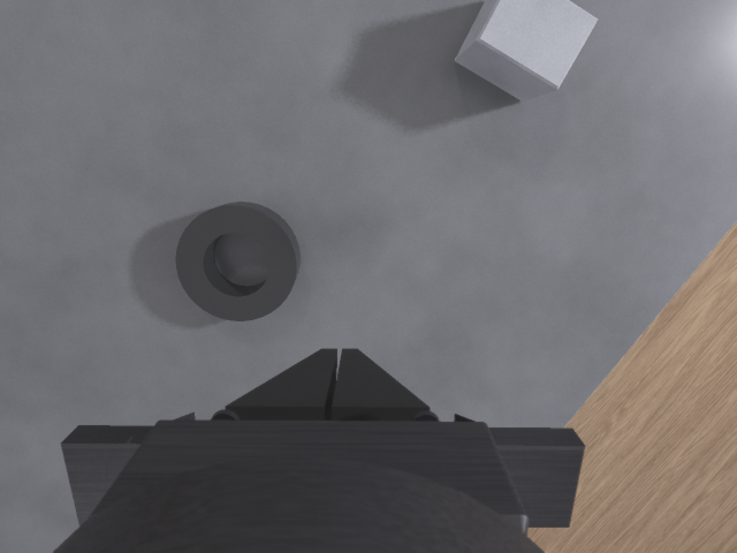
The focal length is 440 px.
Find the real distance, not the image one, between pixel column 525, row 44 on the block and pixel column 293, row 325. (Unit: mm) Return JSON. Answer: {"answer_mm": 173}
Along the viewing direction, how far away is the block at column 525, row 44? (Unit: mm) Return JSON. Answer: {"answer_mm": 177}
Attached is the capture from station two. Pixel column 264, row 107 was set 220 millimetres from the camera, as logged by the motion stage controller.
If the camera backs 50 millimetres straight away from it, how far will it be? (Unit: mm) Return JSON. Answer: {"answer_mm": 270}
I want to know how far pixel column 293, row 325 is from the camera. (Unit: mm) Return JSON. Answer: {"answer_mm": 250}
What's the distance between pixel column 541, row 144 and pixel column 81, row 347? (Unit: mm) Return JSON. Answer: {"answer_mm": 275}
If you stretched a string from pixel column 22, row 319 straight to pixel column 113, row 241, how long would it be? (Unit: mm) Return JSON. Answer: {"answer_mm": 70}
